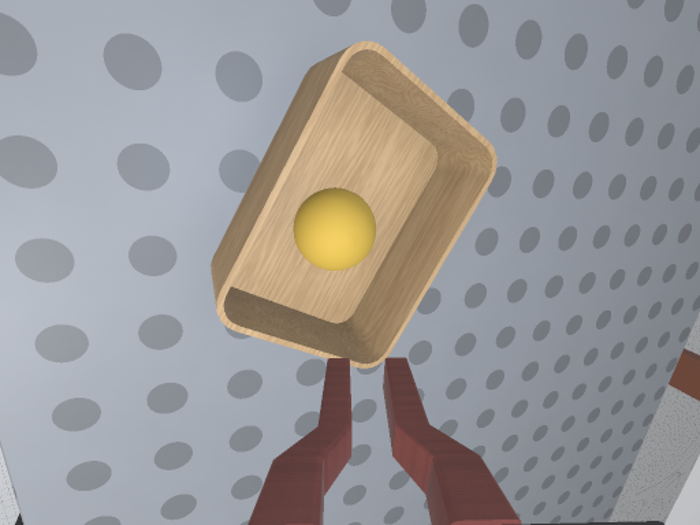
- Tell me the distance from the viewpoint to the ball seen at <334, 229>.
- Around 219 mm.
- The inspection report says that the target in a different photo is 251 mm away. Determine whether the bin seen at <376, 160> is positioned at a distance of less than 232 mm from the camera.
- No.
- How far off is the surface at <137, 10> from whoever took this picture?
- Around 195 mm.
